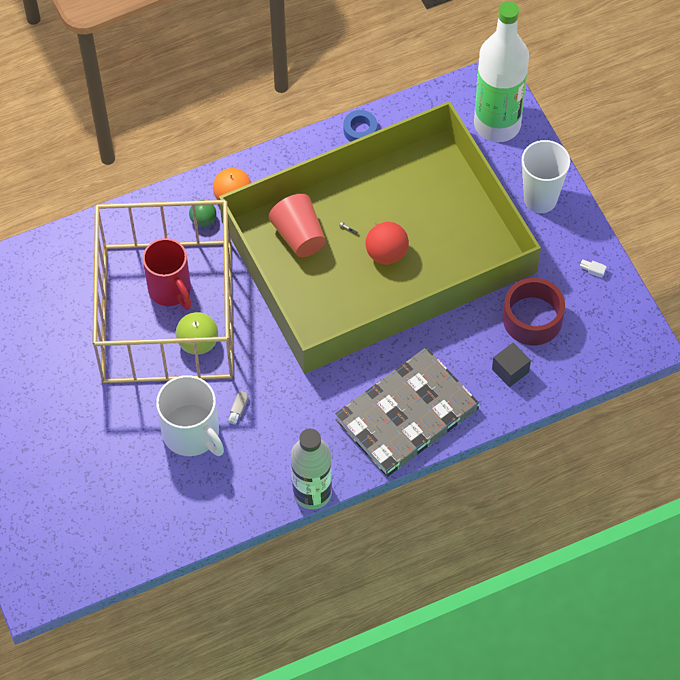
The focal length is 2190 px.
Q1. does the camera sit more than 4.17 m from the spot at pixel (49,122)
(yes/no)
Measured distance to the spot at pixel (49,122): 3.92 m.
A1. No

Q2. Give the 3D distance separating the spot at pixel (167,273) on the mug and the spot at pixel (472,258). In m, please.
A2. 0.43

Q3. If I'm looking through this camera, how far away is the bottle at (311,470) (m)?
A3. 2.77

